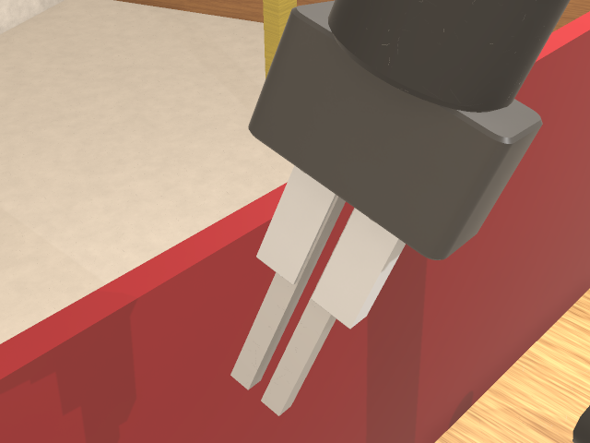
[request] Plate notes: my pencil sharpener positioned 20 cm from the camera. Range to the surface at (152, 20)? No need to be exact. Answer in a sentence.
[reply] The z-distance from the camera to the surface at (152, 20) is 389 cm.
